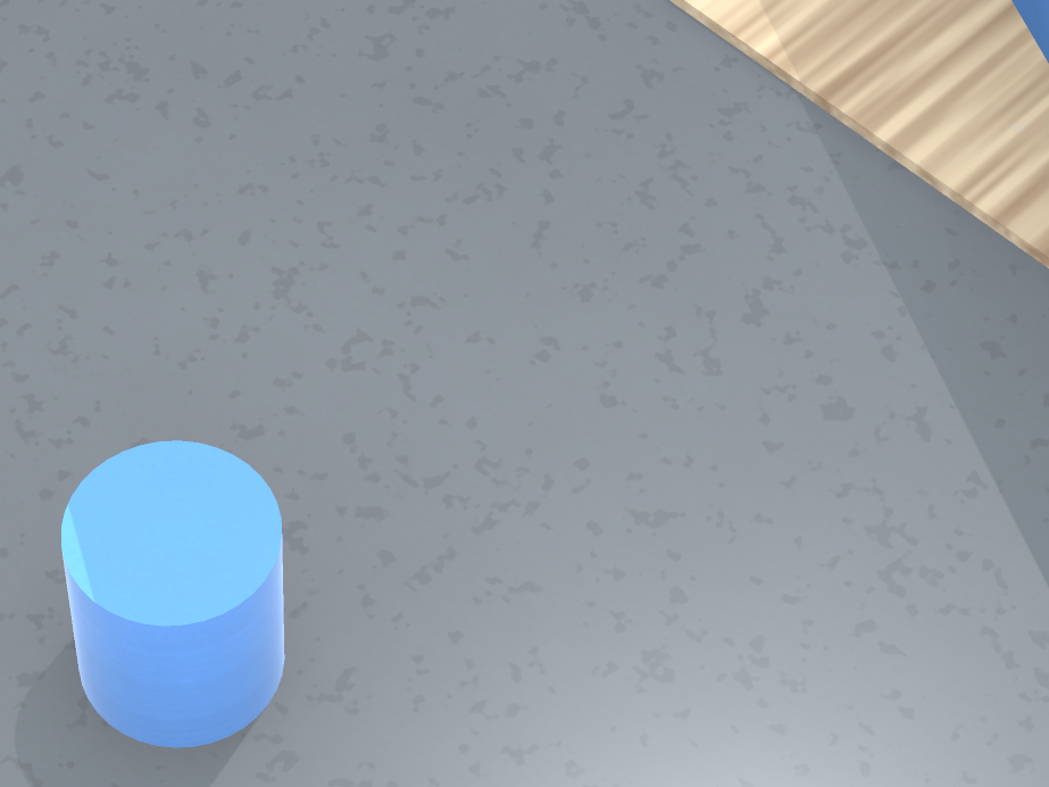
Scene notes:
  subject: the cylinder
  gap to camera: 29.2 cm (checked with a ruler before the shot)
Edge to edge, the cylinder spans 2.3 cm.
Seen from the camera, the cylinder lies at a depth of 29.2 cm.
